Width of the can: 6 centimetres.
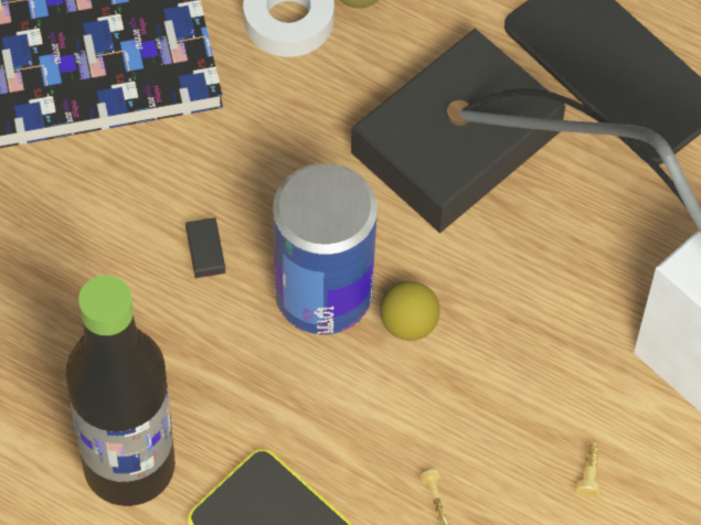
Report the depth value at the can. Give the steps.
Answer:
Physical size ~ 6.0 cm (as stated)
Edge pixels: (274, 249), (374, 249)
Size in pixels = 374 - 274 = 100 px
Focal length ~ 2470 px
Depth = focal length * physical size / size in pixels = 2470 * 6.0 / 100 = 148.2 cm
